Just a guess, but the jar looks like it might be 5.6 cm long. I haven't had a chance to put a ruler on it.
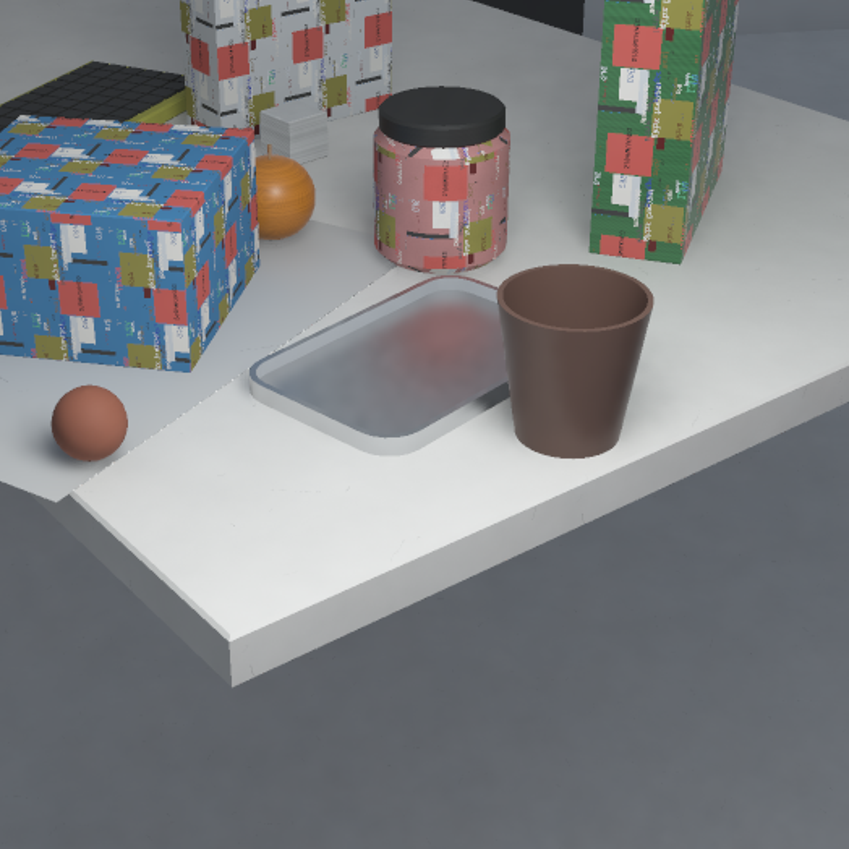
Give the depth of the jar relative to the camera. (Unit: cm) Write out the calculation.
Physical size ~ 12.3 cm
Opposite edges: (441, 86), (441, 273)
Apparent size = 273 - 86 = 187 px
Focal length ~ 1610 px
Distance from the camera = focal length * physical size / apparent size = 1610 * 12.3 / 187 = 105.9 cm
